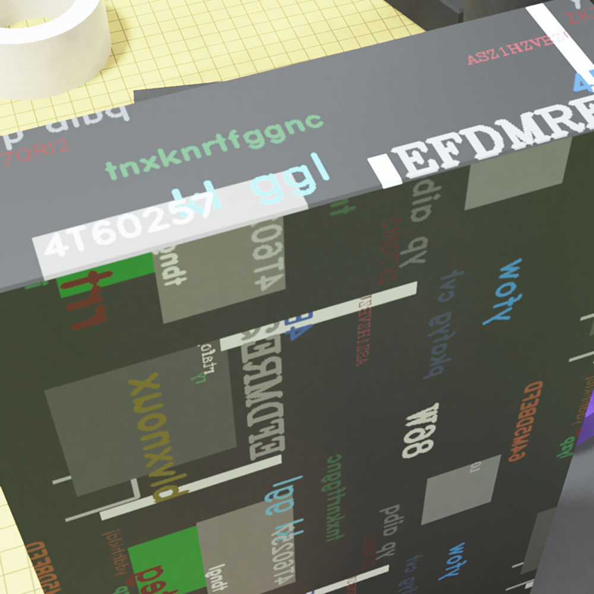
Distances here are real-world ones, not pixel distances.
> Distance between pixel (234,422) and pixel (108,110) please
~10.3 centimeters
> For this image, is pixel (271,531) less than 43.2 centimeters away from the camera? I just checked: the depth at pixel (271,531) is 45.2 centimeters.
No
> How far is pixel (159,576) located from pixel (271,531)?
~4.6 centimeters
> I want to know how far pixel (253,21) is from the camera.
~91.5 centimeters
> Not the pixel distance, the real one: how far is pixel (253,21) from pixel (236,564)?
~55.5 centimeters
